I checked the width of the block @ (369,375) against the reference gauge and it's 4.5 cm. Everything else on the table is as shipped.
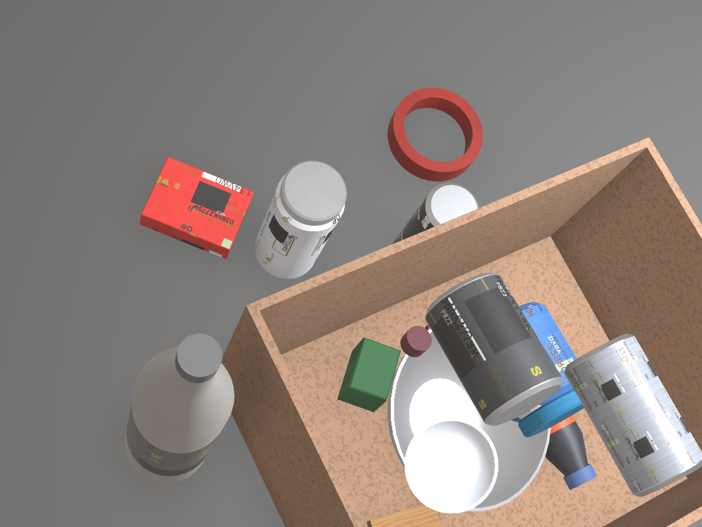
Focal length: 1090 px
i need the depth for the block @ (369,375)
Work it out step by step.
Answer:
Real size ≈ 4.5 cm, as given
Edge pixels: (347, 368), (391, 382)
Size in the image = sqrt((391 - 347)^2 + (382 - 368)^2) = 46 px
Depth = focal length * real size / size in the image = 1090 * 4.5 / 46 = 106.6 cm
